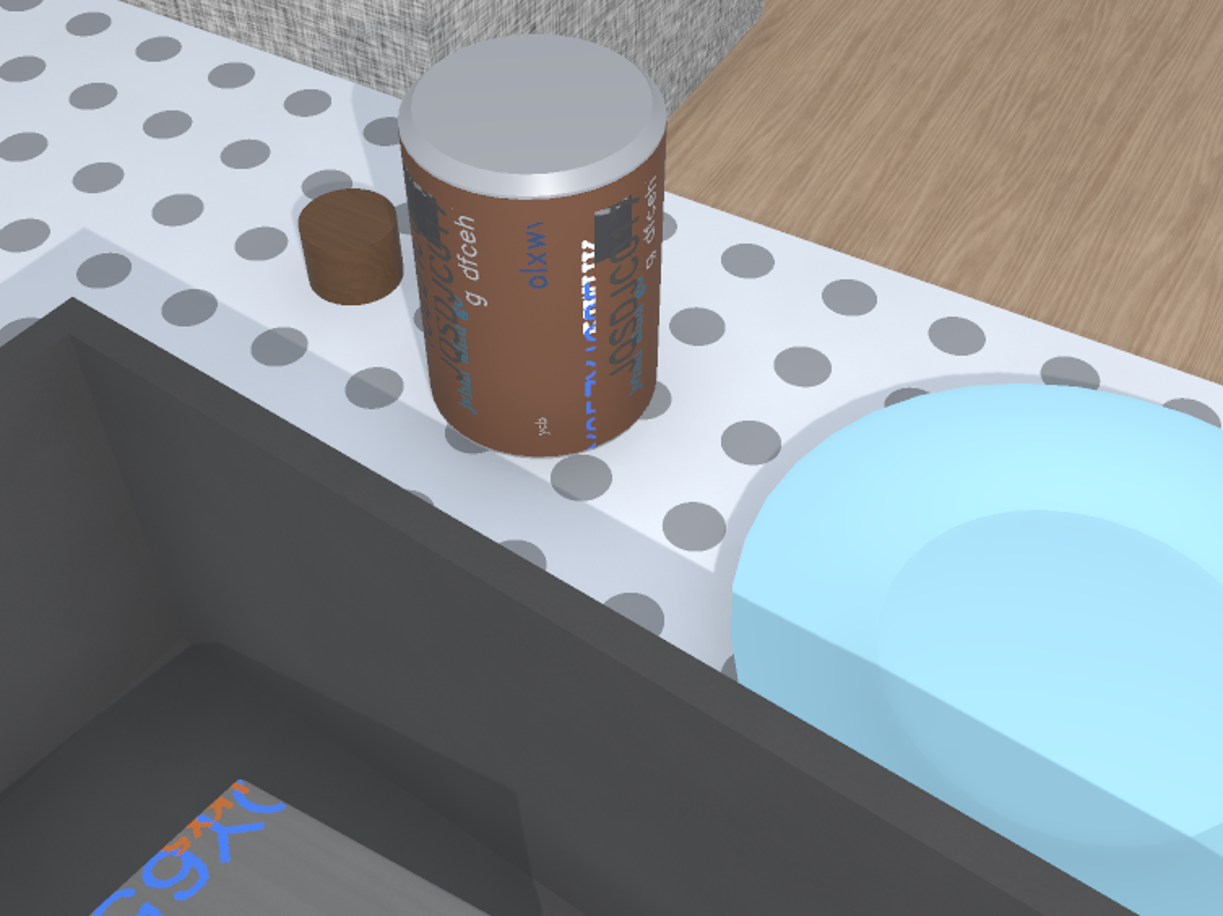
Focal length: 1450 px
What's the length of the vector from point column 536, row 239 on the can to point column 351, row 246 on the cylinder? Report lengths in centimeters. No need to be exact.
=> approx. 12 centimetres
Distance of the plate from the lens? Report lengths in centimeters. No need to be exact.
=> approx. 40 centimetres
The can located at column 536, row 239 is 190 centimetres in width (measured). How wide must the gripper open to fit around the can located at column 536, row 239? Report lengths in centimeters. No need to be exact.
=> It looks closer to 7 centimetres, so I'd double-check that 190 centimetres.
